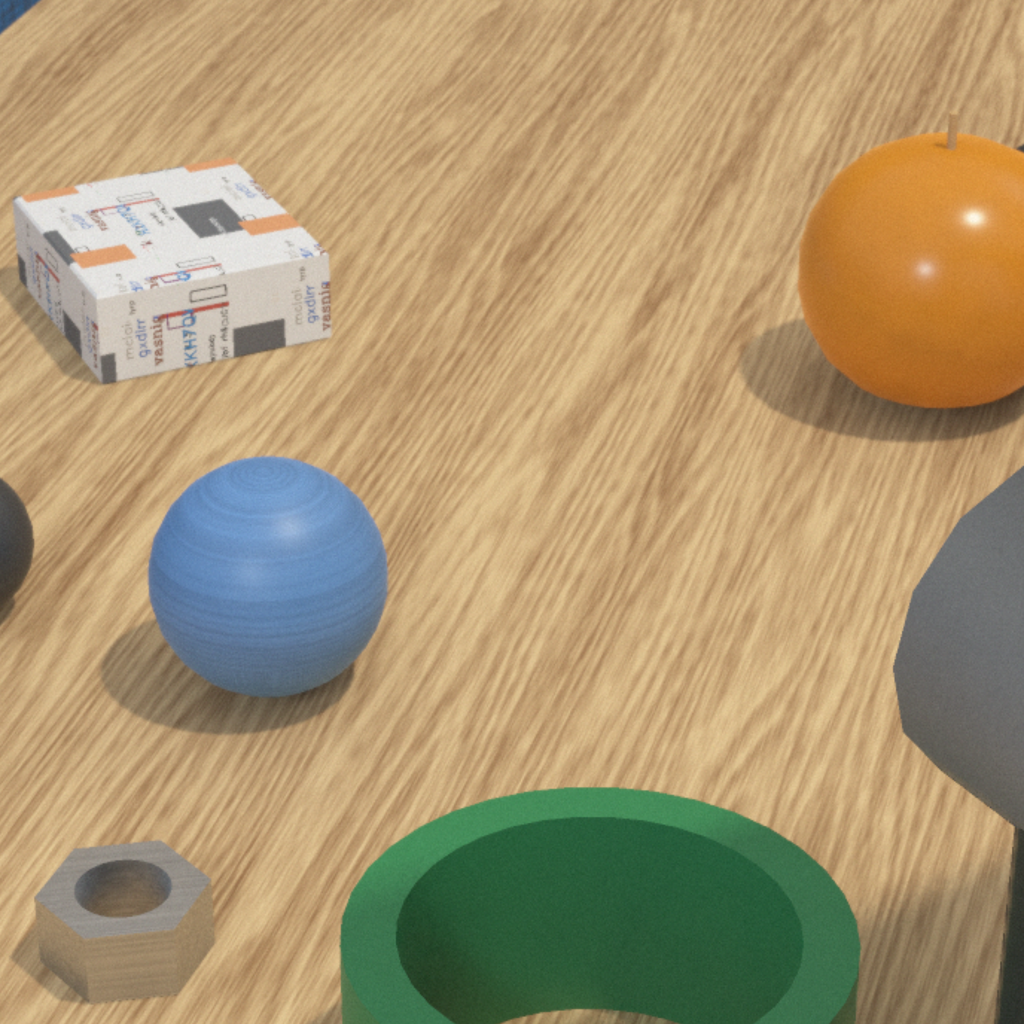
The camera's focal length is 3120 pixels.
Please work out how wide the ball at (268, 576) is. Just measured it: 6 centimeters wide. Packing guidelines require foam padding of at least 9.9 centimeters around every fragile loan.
6 centimeters
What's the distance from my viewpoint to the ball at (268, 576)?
About 77 centimeters
